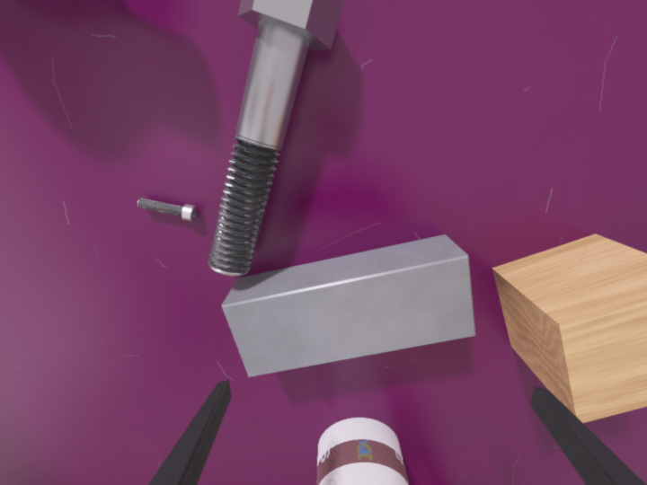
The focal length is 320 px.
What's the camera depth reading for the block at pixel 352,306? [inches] 5.6 in
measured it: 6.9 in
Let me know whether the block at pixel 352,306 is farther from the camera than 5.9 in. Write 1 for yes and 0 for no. 1
